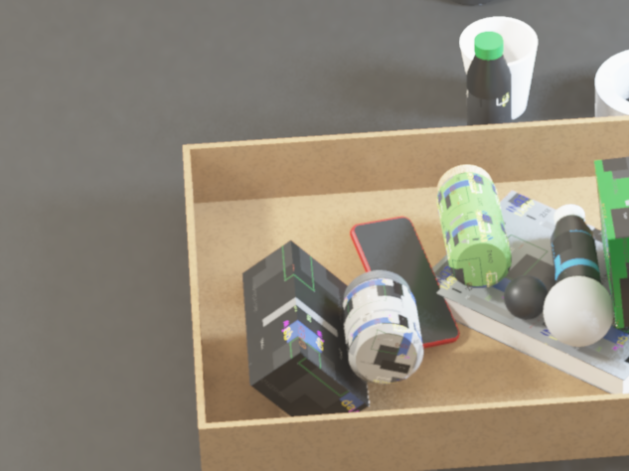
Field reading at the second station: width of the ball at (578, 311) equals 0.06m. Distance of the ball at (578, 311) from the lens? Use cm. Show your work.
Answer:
Real size = 6.0 cm (as stated)
Edge pixels: (554, 287), (603, 335)
Size in the image = √((603 − 554)² + (335 − 287)²) = 69 px
Focal length ≈ 4350 px
Depth = focal length × real size ÷ size in the image = 4350 × 6.0 ÷ 69 = 378.3 cm
